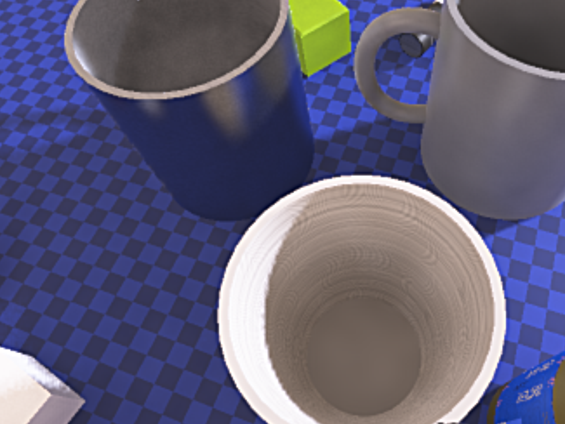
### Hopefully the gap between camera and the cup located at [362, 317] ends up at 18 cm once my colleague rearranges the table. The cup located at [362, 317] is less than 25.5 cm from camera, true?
Yes.

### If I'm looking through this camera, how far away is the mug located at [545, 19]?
21 cm.

